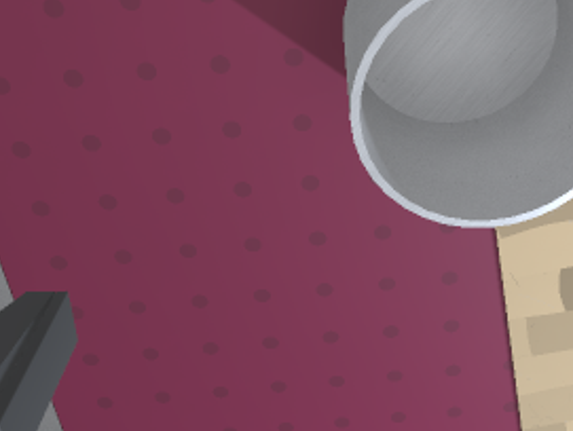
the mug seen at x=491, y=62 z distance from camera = 29.4 centimetres.
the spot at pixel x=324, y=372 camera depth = 40.5 centimetres.
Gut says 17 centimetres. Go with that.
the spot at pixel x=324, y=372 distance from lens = 40.5 centimetres.
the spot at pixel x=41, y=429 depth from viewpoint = 47.5 centimetres.
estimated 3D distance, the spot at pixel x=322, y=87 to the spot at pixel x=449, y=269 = 11.8 centimetres.
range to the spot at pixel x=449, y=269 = 36.3 centimetres.
